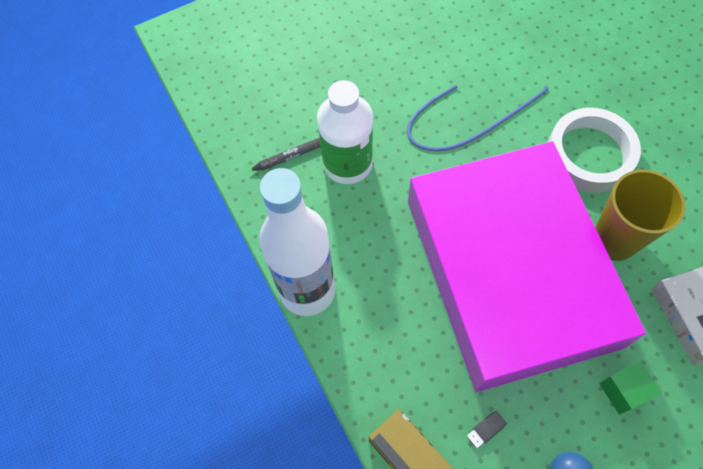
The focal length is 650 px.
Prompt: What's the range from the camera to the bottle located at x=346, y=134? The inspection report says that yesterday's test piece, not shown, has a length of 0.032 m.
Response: 0.659 m

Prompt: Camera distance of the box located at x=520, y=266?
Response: 0.638 m

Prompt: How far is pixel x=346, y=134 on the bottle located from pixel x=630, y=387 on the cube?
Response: 0.366 m

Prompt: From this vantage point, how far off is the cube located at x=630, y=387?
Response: 0.611 m

